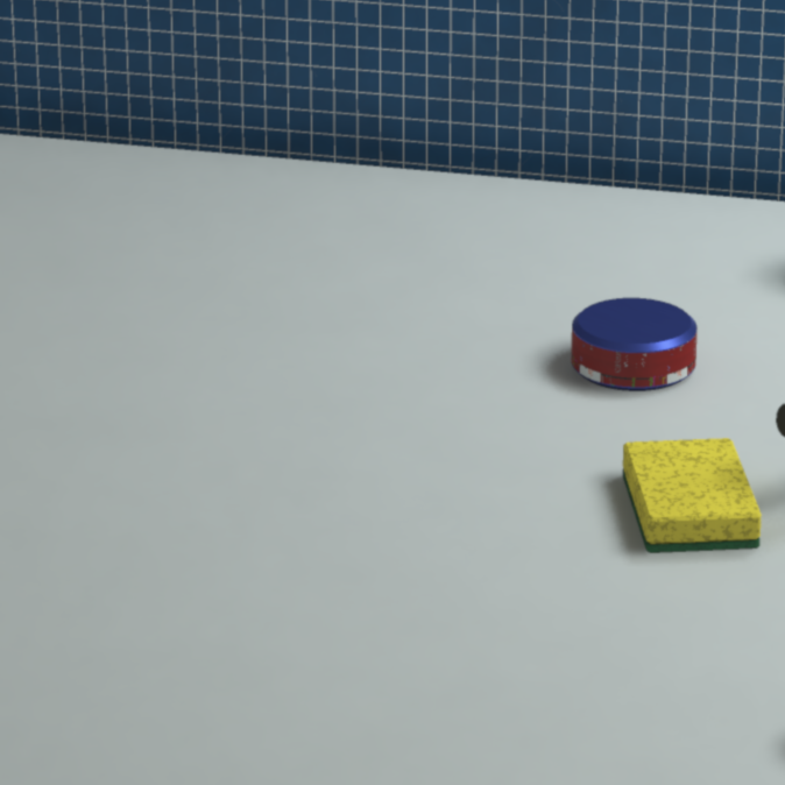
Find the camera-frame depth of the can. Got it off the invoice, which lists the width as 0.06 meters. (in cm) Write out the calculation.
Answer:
Physical size ~ 6.0 cm (as stated)
Opposite edges: (572, 341), (695, 347)
Apparent size = sqrt((695 - 572)**2 + (347 - 341)**2) = 123 px
Focal length ~ 3390 px
Depth = focal length * physical size / apparent size = 3390 * 6.0 / 123 = 165.4 cm
